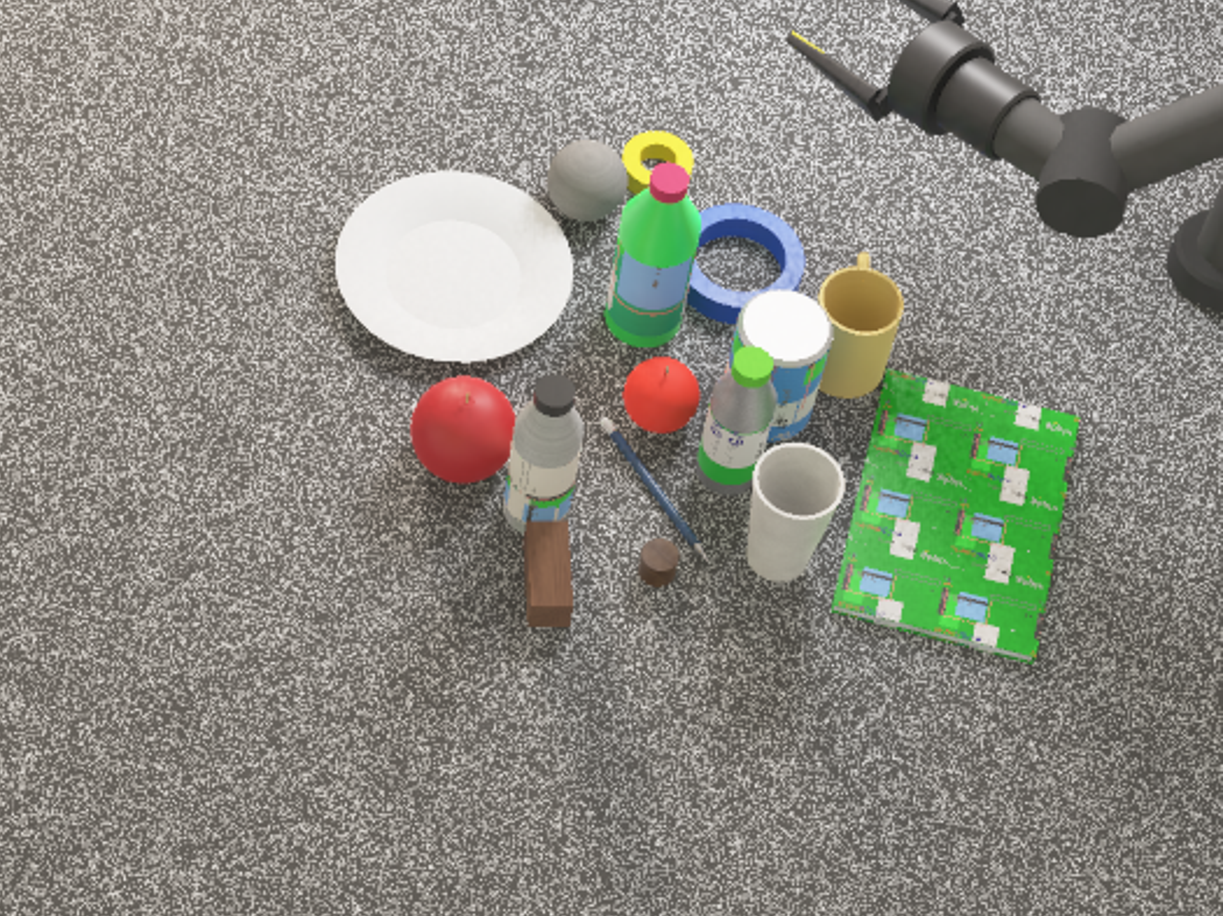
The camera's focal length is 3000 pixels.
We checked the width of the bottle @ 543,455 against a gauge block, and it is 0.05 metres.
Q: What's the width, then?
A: 0.05 metres
